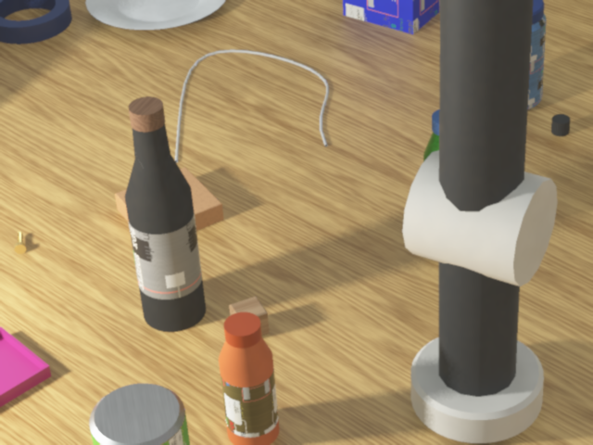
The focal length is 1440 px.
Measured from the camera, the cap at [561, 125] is 156.3 cm away.
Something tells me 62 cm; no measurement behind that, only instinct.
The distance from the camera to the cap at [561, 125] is 156.3 cm.
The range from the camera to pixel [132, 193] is 126.9 cm.
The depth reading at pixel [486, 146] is 105.6 cm.
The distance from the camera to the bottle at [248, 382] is 117.3 cm.
